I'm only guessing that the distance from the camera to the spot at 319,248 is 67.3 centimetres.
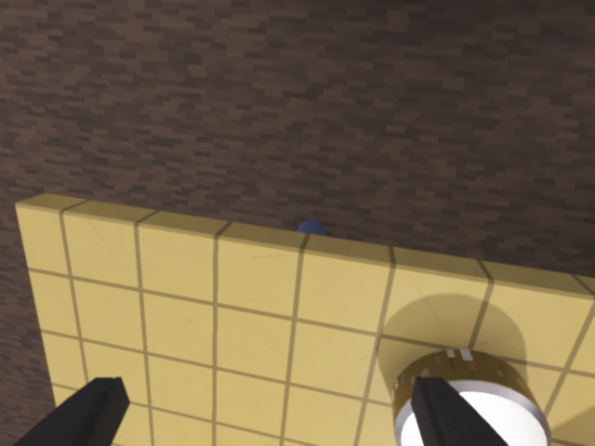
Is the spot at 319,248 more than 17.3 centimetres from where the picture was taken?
Yes

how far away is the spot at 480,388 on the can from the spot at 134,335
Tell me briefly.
Close to 23.6 centimetres.

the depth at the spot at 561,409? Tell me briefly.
22.7 centimetres, roughly.

